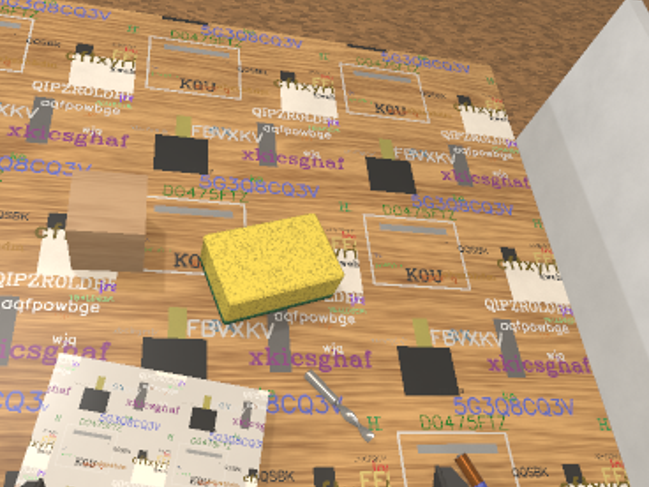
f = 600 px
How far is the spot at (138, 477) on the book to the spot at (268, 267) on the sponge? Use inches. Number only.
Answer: 7.1
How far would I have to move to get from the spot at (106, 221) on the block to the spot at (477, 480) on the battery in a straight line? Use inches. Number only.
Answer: 13.2
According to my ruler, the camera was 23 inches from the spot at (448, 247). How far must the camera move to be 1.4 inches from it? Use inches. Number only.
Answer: 21.6
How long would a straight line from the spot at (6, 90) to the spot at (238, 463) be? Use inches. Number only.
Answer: 15.7
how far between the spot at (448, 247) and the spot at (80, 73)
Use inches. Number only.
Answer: 15.4
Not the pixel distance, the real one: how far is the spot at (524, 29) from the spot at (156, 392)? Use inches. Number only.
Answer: 84.6
